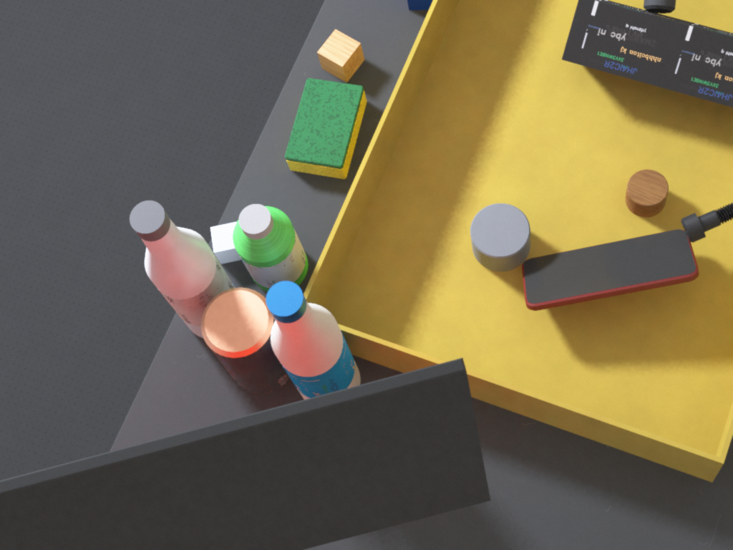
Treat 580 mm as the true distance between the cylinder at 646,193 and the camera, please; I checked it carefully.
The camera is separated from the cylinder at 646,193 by 580 mm.
